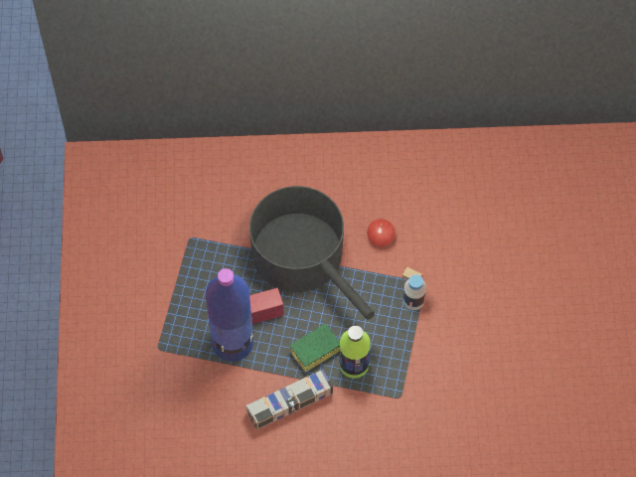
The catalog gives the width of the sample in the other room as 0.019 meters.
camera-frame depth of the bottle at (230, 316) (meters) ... 3.5
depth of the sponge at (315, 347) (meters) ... 3.6
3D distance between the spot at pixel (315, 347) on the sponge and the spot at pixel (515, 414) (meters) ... 0.4
